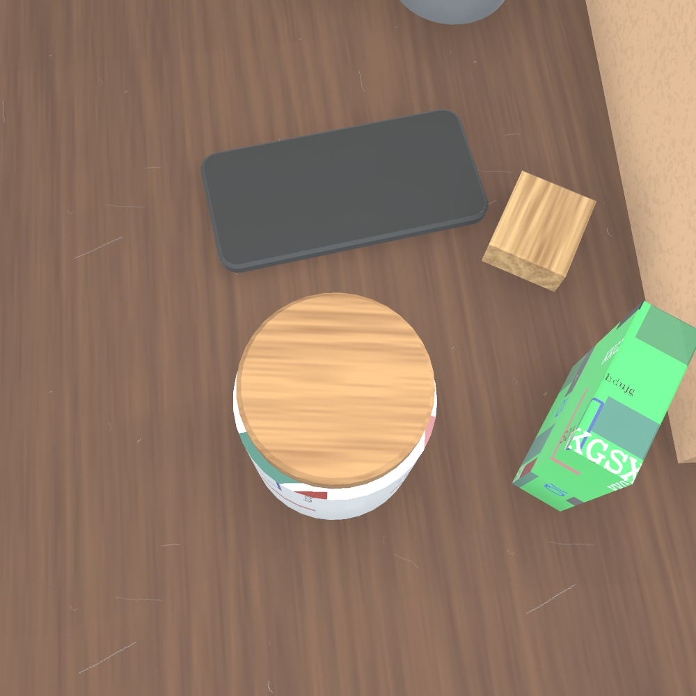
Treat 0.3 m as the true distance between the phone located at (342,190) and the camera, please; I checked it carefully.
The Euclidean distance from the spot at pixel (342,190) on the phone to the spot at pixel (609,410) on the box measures 0.142 m.
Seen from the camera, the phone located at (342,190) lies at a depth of 0.3 m.
